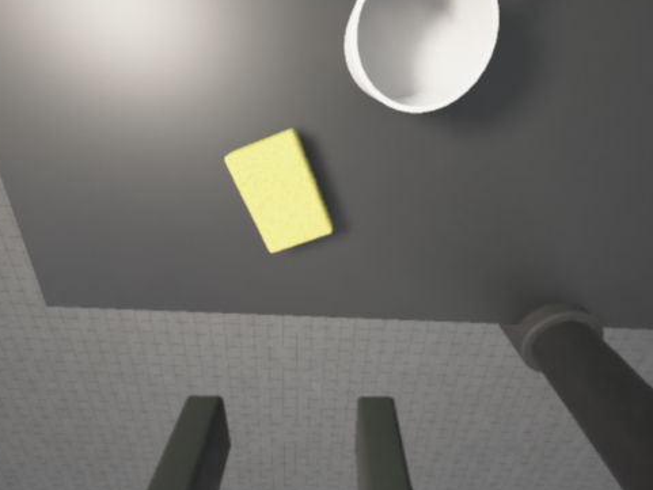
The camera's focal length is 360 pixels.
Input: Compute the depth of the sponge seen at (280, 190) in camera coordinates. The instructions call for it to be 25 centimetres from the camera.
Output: Roughly 31.5 centimetres from the viewpoint.
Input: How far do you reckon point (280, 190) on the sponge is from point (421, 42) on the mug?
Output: It's about 16.4 centimetres.
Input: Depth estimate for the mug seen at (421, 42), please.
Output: I'd say 28.7 centimetres.
